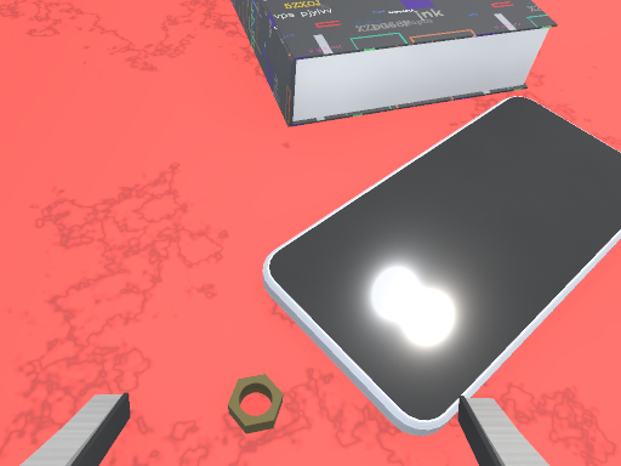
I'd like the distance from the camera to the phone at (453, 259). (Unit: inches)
6.7
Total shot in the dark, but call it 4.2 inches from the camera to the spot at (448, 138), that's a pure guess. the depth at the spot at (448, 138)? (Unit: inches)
8.1
